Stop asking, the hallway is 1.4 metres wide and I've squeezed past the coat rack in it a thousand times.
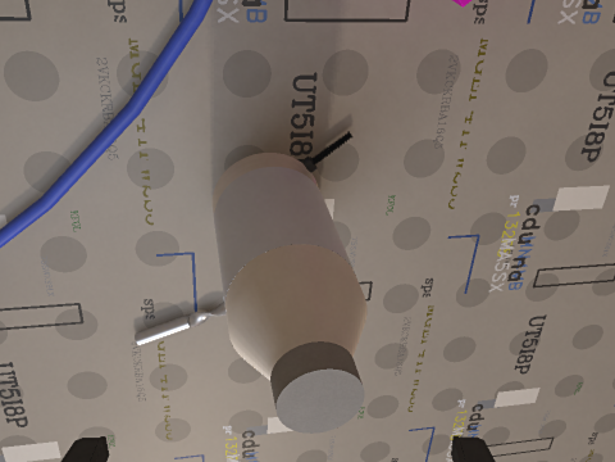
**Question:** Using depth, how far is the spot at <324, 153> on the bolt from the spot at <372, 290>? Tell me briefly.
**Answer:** roughly 0.097 metres

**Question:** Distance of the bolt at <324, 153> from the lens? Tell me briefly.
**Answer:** I'd say 0.309 metres.

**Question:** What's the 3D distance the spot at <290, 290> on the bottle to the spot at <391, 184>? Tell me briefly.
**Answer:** roughly 0.124 metres

